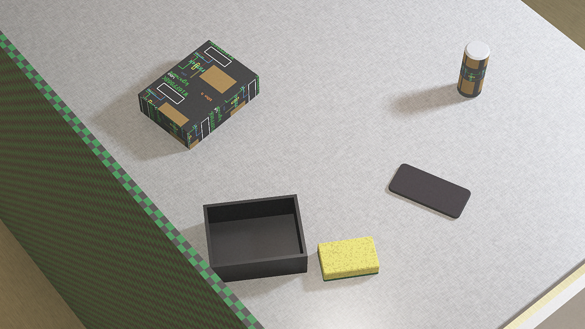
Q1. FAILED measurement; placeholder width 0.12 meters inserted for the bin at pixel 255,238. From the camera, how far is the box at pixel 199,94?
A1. 2.36 meters

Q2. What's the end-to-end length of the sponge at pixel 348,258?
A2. 0.11 meters

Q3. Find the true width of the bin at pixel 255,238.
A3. 0.19 meters

